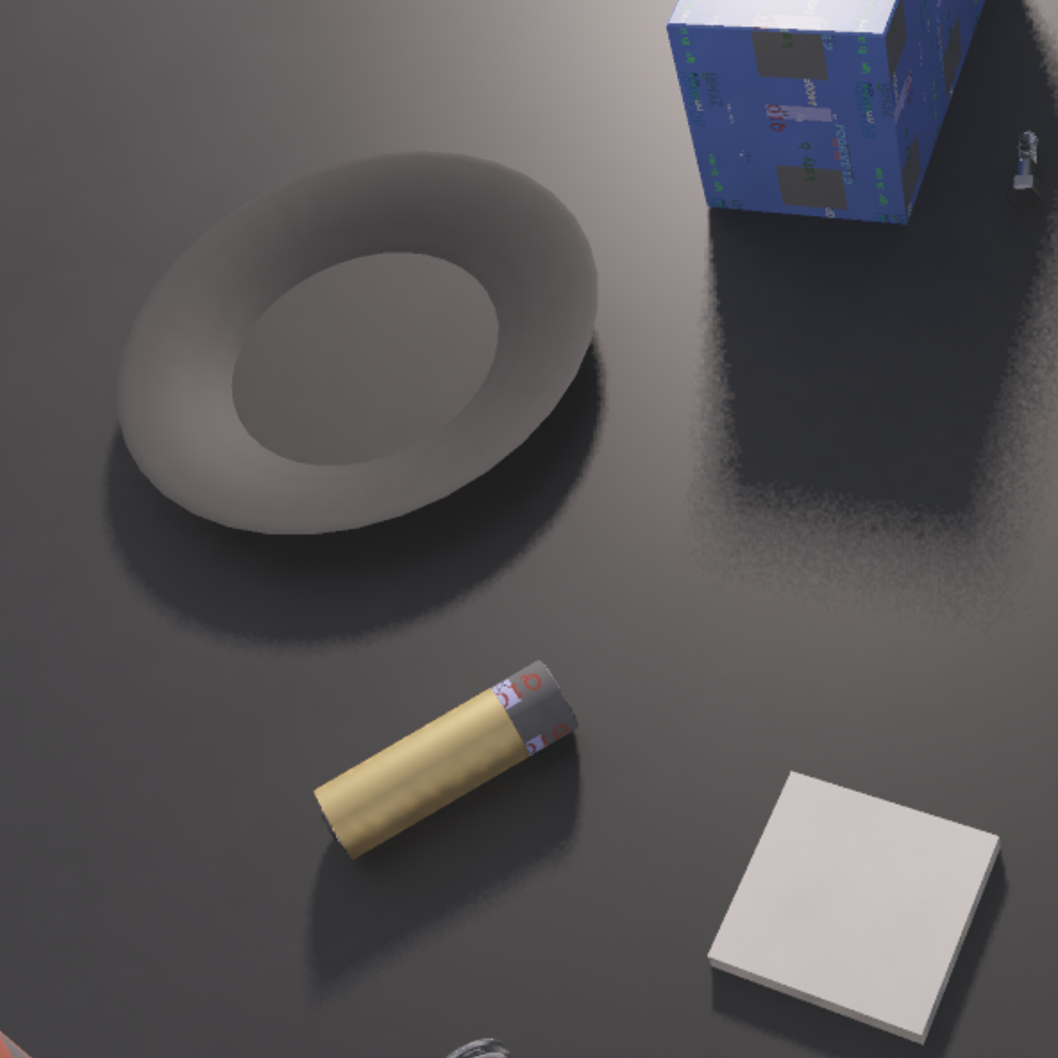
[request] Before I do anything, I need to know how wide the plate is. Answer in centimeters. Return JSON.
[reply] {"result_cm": 15.9}
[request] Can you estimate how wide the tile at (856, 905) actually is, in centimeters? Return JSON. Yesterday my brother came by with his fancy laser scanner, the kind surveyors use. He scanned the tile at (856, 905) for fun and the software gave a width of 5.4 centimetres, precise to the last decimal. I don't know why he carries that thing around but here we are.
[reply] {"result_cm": 5.4}
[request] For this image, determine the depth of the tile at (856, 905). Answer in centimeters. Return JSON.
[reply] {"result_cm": 46.8}
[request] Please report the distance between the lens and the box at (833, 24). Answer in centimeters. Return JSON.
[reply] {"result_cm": 55}
